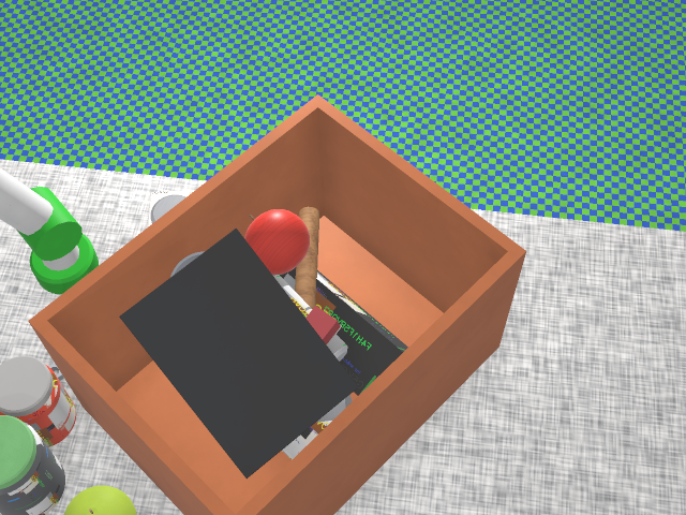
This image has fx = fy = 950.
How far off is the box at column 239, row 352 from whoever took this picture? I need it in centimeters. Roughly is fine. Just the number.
86
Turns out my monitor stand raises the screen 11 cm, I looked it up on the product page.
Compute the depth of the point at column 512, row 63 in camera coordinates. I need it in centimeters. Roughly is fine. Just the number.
231
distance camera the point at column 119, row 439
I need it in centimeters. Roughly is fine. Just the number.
104
